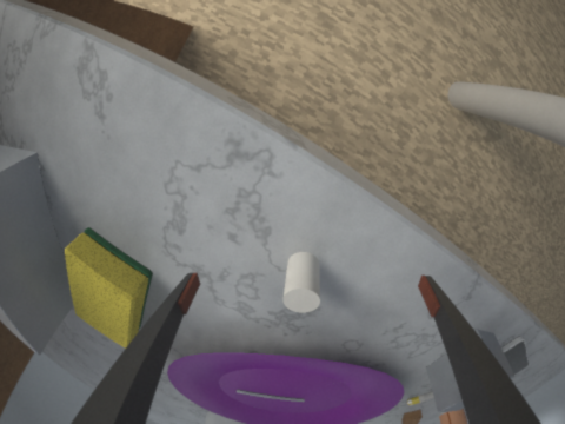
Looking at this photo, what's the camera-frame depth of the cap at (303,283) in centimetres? 11.2
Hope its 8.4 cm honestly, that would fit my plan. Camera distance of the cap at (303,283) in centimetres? 11.2
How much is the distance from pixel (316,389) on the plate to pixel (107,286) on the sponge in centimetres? 21.3
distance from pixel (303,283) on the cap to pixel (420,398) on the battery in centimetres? 28.5
